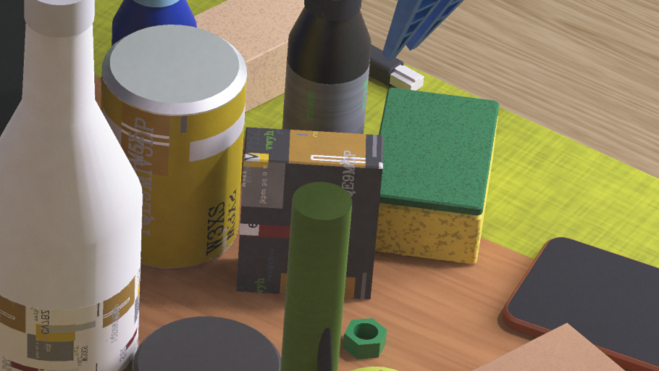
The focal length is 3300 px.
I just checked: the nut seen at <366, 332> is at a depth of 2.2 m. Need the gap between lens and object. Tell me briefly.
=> The stated value is 2.2 m.
